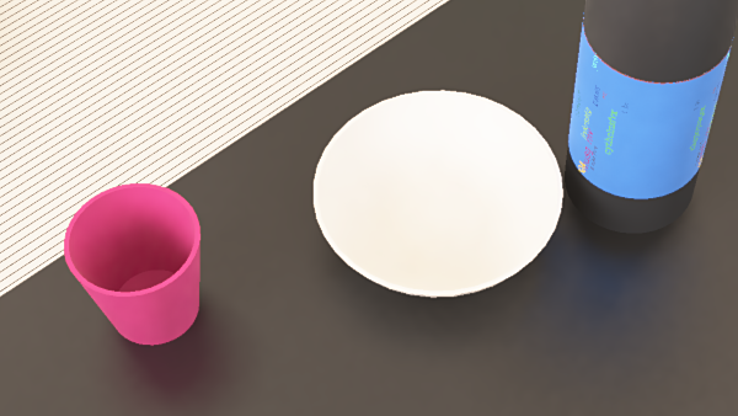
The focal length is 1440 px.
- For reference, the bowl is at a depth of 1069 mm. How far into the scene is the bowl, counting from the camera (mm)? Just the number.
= 1069
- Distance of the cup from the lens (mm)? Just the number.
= 1021
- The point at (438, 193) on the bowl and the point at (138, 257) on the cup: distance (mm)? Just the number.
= 223
